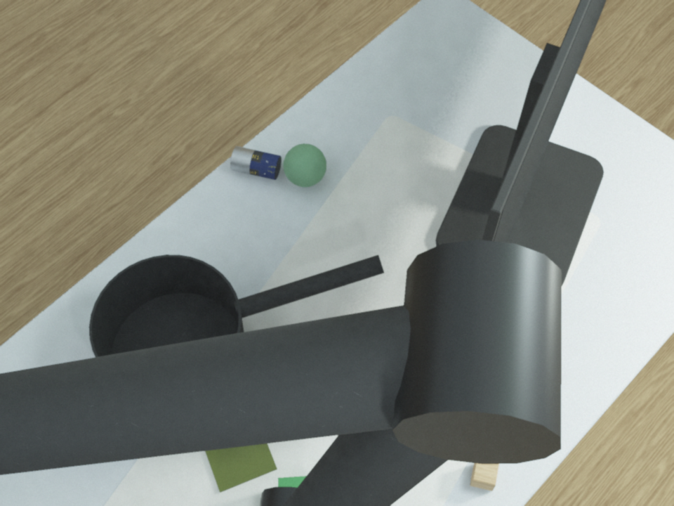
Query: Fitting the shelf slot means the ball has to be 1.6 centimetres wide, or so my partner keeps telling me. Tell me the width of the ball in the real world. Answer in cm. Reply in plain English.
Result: It measures about 5.5 centimetres.
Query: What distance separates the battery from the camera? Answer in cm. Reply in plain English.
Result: 123.4 centimetres, roughly.
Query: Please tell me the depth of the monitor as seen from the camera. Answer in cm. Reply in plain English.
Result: About 124.9 centimetres.
